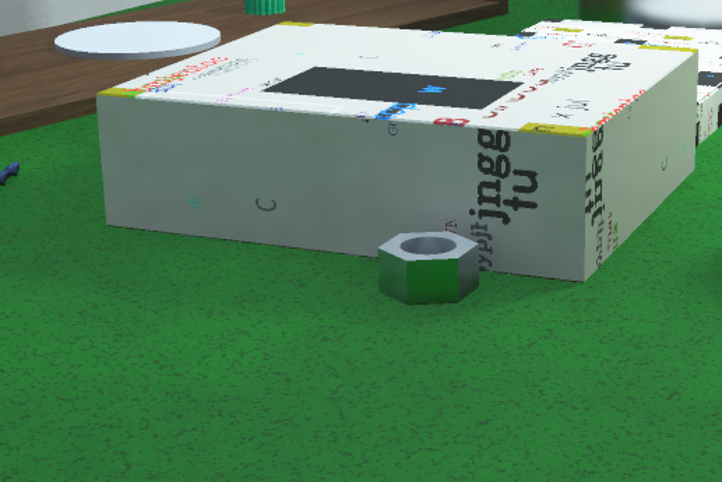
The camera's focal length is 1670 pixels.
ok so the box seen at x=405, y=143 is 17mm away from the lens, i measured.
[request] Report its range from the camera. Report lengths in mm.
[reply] About 628mm, going by the photo. Is 17mm a typo?
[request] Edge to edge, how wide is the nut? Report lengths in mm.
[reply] Close to 36mm.
